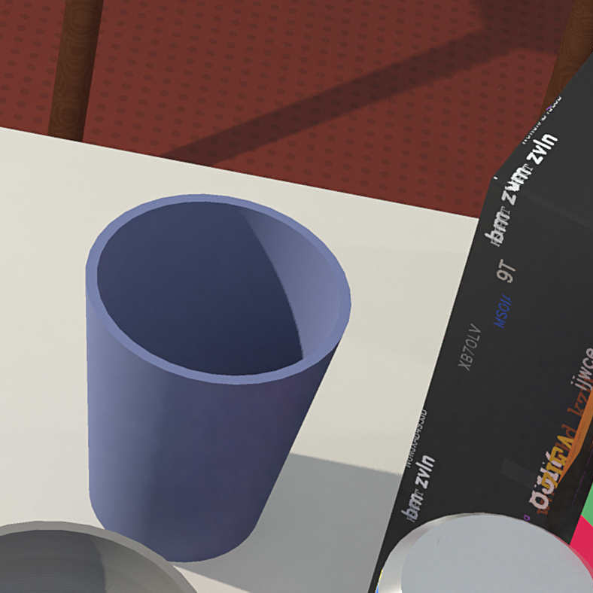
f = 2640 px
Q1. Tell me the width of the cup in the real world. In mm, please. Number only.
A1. 64

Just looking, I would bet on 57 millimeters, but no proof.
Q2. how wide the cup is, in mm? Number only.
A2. 64

